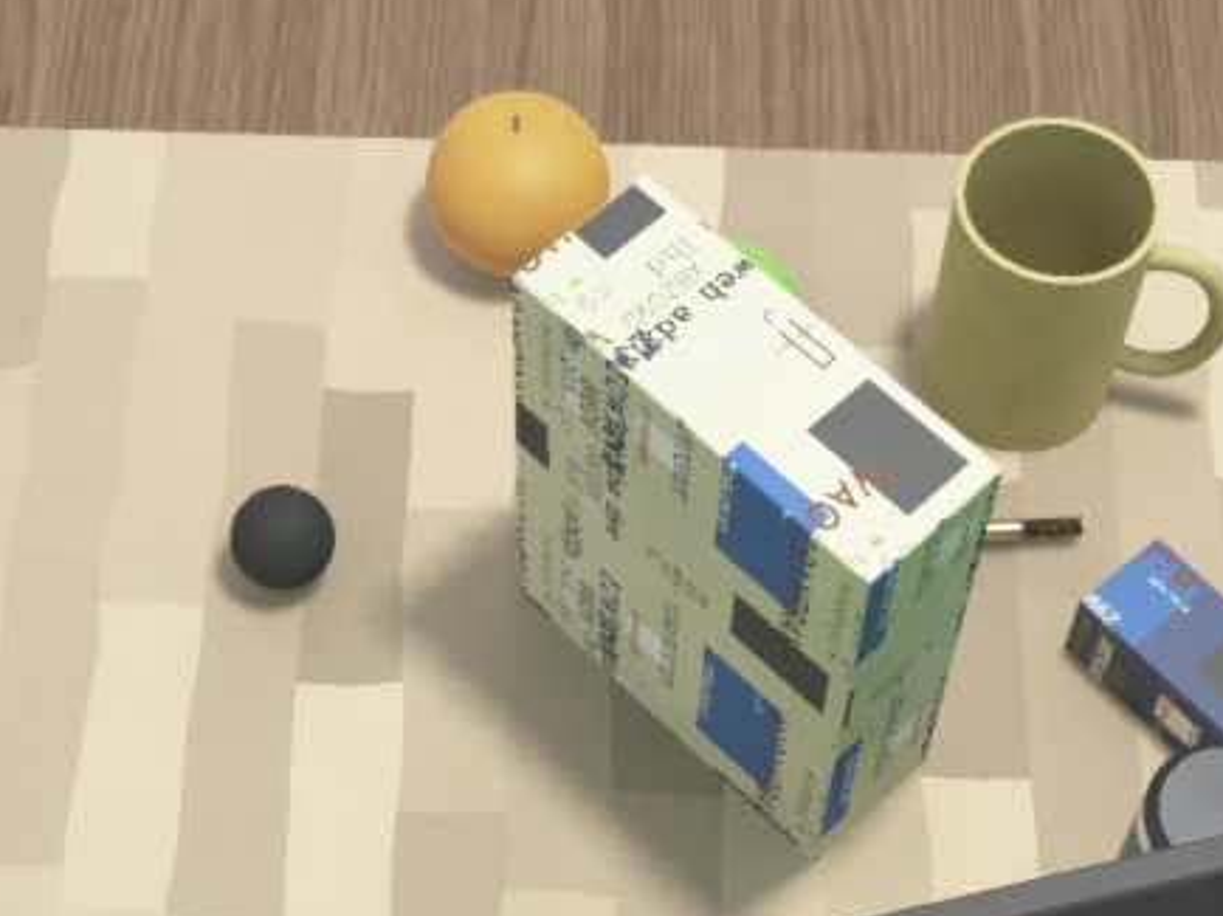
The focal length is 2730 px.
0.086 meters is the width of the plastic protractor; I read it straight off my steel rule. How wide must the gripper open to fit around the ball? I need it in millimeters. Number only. 37
